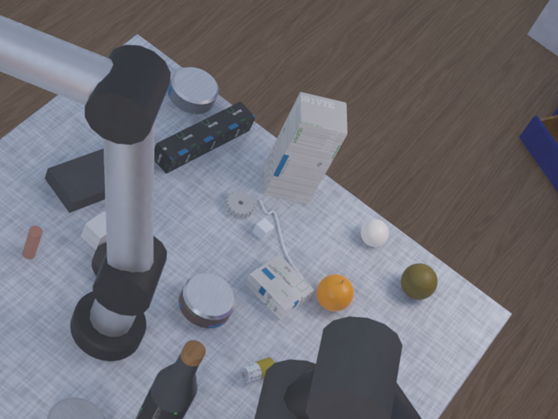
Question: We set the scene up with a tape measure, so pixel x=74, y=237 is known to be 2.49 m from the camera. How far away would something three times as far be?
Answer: 7.47 m.

